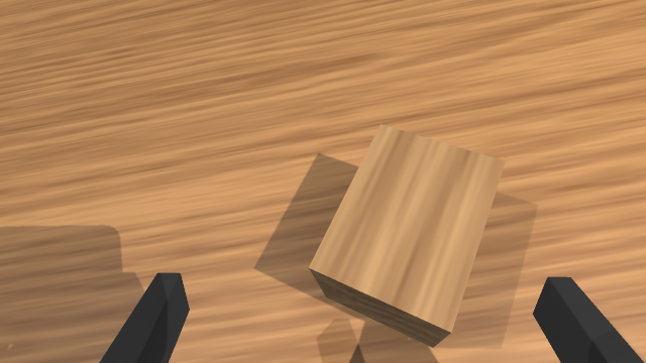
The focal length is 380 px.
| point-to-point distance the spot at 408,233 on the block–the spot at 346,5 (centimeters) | 20.2 |
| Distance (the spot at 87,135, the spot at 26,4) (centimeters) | 18.6 |
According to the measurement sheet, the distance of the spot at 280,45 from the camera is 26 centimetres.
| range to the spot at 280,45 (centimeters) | 26 |
